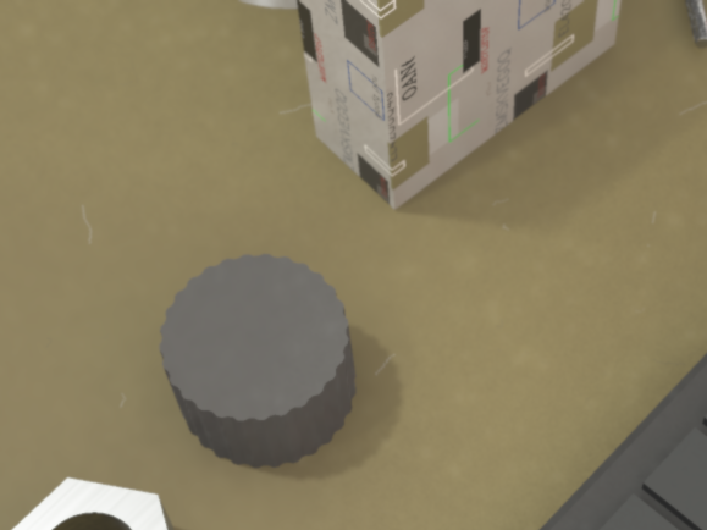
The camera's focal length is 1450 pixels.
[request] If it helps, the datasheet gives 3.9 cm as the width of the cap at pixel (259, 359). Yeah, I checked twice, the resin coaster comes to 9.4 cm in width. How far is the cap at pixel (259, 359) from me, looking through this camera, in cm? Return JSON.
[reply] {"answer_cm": 30.7}
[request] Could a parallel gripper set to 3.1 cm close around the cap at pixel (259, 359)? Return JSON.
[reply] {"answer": false}
